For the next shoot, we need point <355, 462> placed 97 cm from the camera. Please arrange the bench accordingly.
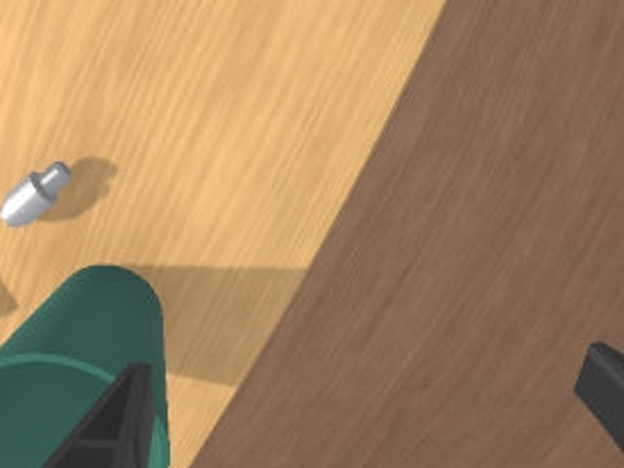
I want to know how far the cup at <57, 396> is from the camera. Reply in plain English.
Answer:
Looks like 22.1 cm.
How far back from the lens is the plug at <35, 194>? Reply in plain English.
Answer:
The plug at <35, 194> sits about 21.1 cm away.
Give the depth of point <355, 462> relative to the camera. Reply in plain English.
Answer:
The depth is 126.3 cm.
